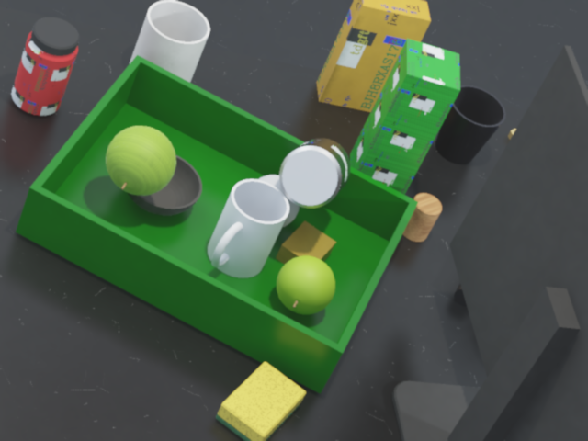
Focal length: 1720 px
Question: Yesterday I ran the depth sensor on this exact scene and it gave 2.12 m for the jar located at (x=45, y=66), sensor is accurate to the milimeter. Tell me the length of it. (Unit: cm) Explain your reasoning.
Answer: Distance from the camera ≈ 212.0 cm (from the question)
Edge pixels: (32, 113), (60, 19)
Size in pixels = √((60 - 32)² + (113 - 19)²) = 98 px
Actual size = distance from the camera × size in pixels / focal length = 212.0 × 98 / 1720 = 12.1 cm
